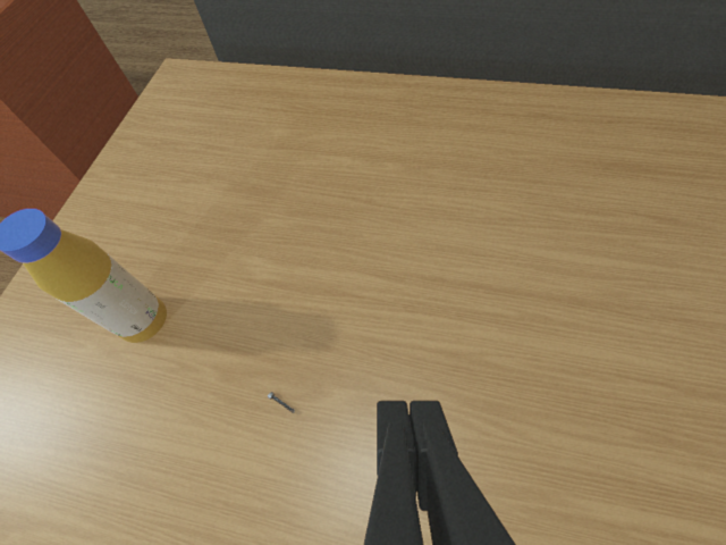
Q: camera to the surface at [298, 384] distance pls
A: Maybe 321 millimetres.
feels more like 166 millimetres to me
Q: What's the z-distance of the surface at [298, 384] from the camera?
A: 321 millimetres from the camera.
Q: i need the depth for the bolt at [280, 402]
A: Maybe 311 millimetres.
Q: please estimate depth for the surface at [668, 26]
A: That's 497 millimetres.
